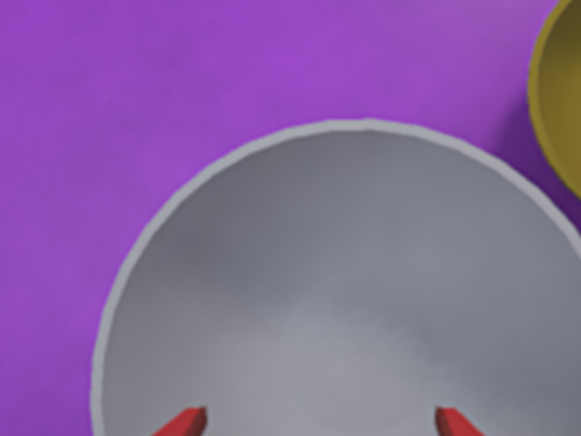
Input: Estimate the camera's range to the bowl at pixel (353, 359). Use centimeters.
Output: 18.3 centimetres
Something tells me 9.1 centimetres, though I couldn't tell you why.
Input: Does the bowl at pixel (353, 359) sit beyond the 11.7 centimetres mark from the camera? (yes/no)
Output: yes
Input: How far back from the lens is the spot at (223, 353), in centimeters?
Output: 18.2 centimetres
